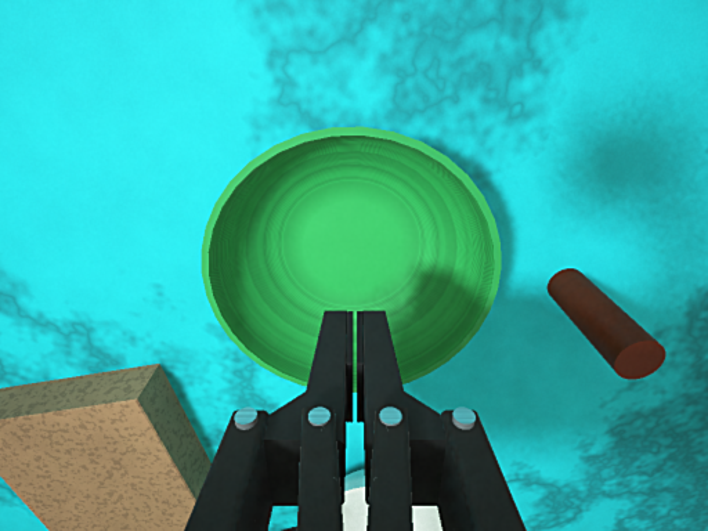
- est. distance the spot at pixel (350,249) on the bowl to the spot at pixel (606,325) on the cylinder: 12.1 cm
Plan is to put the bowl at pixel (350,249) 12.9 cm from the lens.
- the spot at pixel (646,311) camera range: 23 cm
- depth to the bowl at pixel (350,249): 20.6 cm
